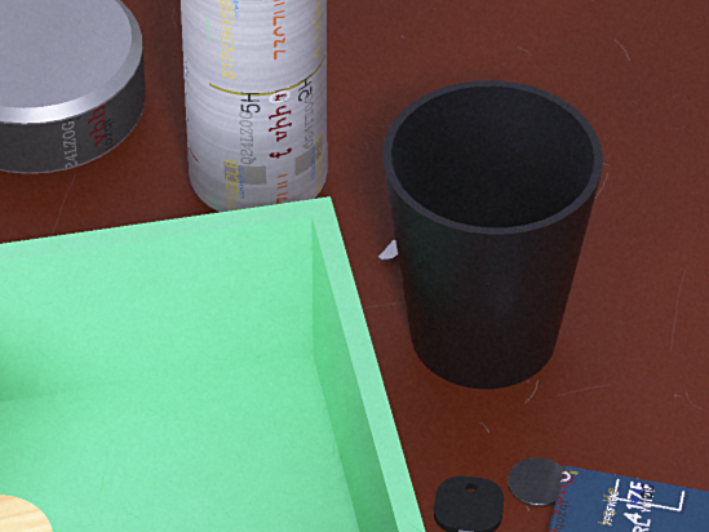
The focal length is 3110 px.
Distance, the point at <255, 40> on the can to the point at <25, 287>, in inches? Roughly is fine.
5 inches
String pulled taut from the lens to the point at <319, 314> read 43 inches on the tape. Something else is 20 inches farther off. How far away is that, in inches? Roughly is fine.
63 inches
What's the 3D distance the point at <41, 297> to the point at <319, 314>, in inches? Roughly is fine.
4 inches
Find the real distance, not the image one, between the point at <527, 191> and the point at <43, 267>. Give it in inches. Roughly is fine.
7 inches
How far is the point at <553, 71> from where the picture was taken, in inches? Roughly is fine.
49 inches
